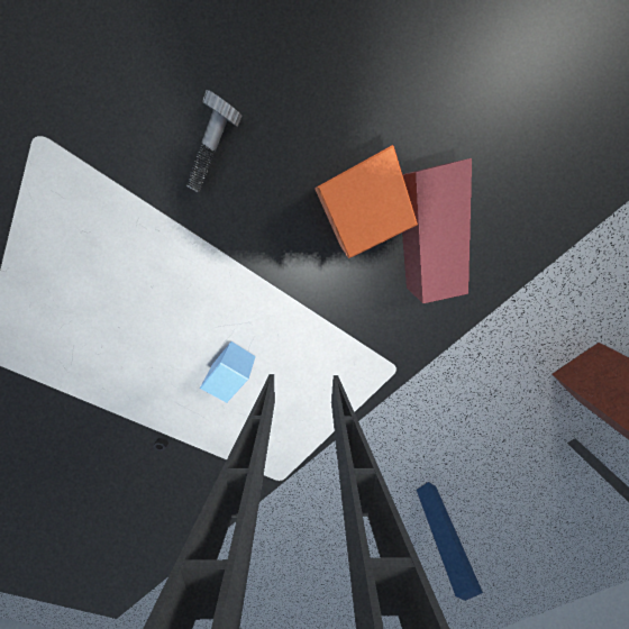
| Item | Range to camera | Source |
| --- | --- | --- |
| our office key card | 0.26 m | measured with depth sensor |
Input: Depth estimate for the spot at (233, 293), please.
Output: 0.287 m
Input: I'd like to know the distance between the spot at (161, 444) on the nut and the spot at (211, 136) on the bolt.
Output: 0.395 m
